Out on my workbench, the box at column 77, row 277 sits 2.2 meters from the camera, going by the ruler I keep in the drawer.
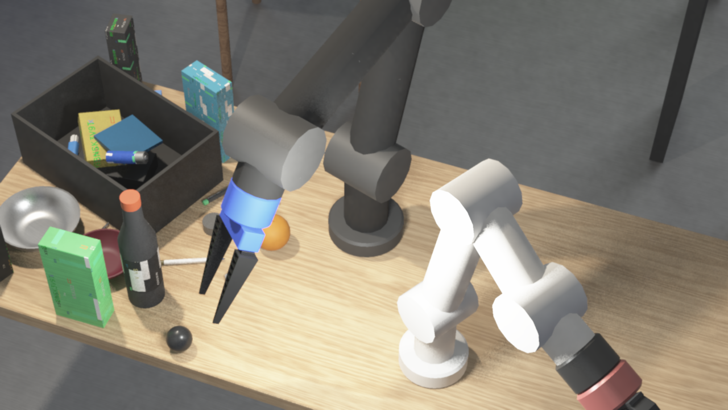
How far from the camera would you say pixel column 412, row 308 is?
The depth is 2.1 meters.

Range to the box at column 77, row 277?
The camera is 2.2 meters from the box at column 77, row 277.

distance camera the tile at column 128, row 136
The camera is 2.48 meters from the tile at column 128, row 136.

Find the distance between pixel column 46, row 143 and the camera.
2.44 meters from the camera.

